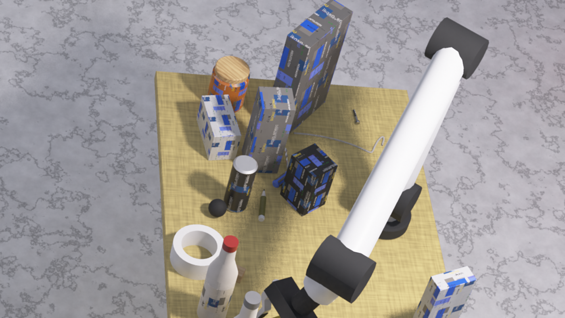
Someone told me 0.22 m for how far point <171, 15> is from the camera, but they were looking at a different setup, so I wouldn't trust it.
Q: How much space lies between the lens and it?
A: Seen from the camera, point <171, 15> lies at a depth of 4.56 m.
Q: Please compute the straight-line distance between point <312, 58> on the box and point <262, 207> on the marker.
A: Measured point to point, point <312, 58> on the box and point <262, 207> on the marker are 0.34 m apart.
